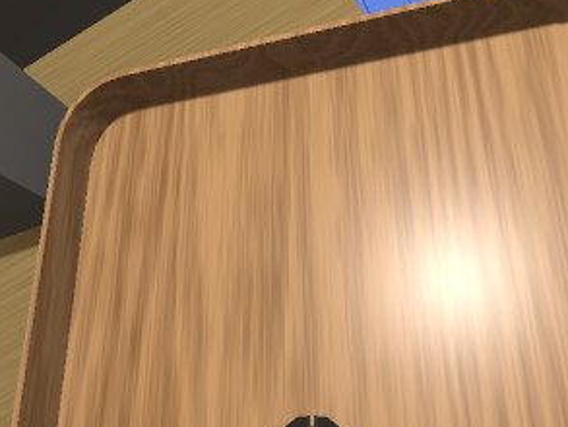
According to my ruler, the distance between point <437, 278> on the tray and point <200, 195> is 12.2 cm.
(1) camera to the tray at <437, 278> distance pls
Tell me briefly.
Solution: That's 18.8 cm.
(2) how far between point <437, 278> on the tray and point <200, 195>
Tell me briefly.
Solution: No need to estimate: it's 12.2 cm.
